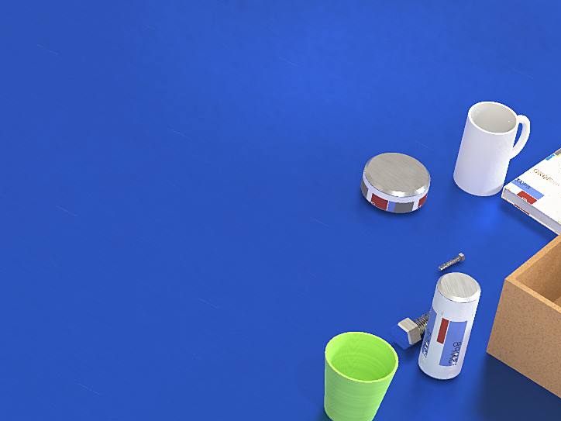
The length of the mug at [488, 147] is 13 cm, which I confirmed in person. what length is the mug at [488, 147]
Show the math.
Real size: about 13.0 cm, as given
There's nothing to calculate: the length is 13.0 cm.
